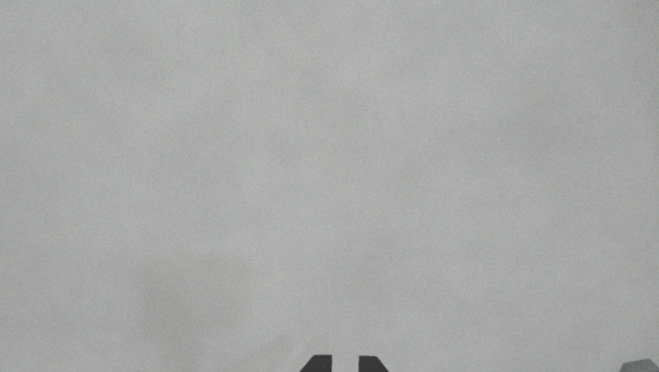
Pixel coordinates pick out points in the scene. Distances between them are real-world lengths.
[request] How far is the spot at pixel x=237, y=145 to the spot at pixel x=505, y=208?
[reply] 11.7 cm
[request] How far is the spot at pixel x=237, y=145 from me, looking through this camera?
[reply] 21.7 cm
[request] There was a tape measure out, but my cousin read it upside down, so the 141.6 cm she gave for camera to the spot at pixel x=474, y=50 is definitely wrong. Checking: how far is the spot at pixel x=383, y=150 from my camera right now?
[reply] 21.3 cm
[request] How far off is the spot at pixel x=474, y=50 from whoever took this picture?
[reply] 20.3 cm
